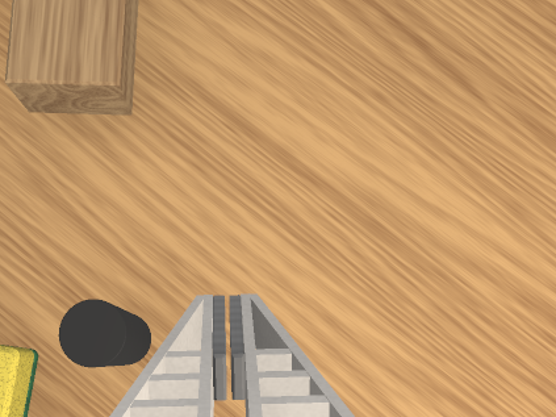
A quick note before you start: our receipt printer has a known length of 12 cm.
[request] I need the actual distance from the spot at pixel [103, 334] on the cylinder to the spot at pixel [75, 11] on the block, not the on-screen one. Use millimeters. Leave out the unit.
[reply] 139
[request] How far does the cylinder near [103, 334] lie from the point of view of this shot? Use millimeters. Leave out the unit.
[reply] 228
